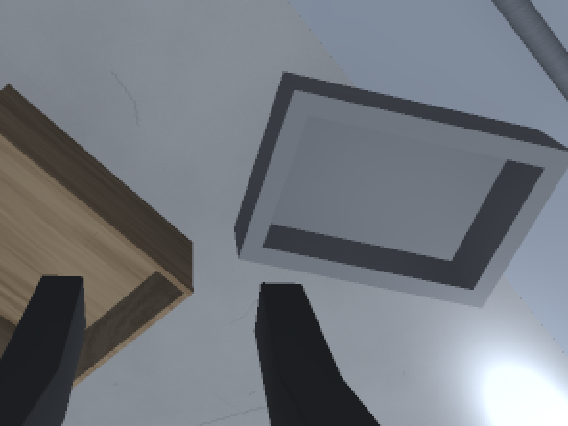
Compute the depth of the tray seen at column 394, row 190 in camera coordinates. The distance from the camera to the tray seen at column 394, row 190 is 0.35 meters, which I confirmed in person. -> The camera is 0.35 meters from the tray seen at column 394, row 190.
